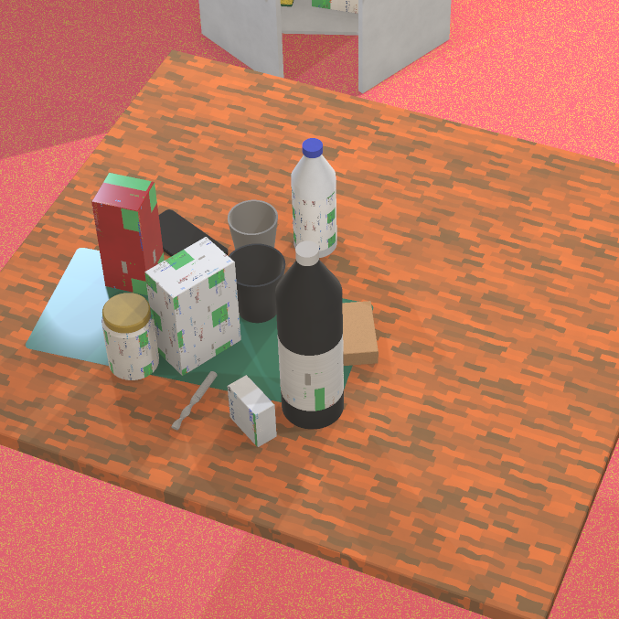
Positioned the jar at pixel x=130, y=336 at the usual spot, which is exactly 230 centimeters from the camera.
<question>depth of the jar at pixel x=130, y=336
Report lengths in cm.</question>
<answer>230</answer>
